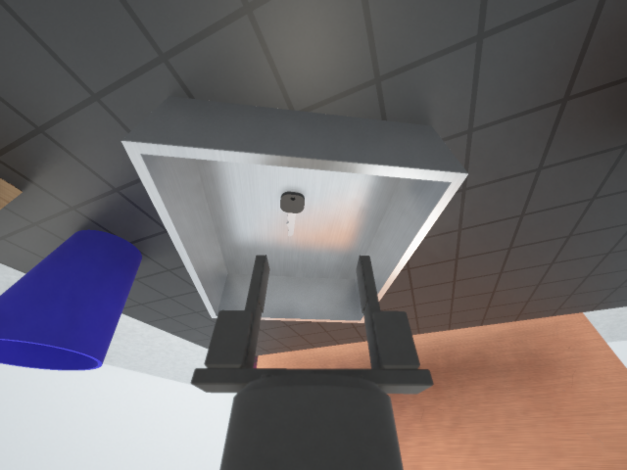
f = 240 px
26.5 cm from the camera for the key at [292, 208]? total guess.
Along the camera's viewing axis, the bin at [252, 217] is 22.2 cm out.
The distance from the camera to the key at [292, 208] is 20.8 cm.
